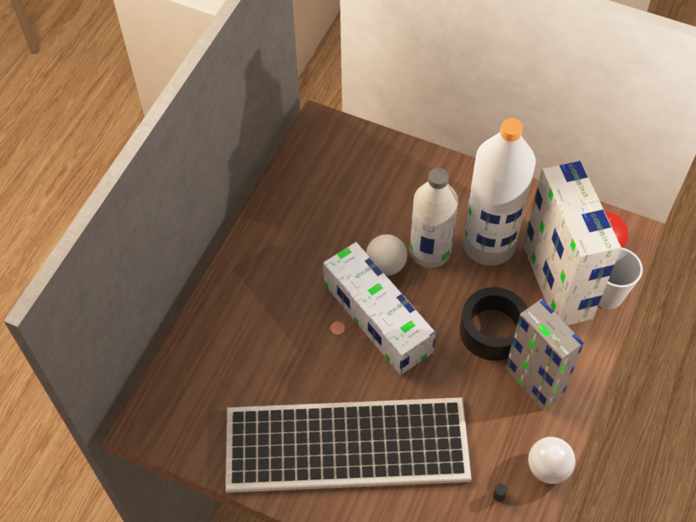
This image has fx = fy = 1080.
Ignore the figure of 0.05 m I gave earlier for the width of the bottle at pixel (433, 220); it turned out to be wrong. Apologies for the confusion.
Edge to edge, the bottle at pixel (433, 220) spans 0.07 m.
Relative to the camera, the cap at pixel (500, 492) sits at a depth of 1.54 m.
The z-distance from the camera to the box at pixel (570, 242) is 1.55 m.
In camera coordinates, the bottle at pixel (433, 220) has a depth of 1.65 m.
